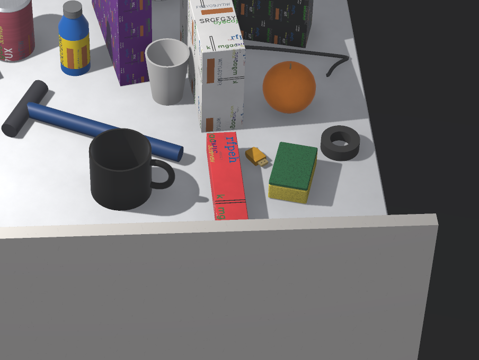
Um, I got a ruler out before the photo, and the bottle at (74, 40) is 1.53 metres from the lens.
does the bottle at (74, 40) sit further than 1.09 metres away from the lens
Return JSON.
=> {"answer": true}
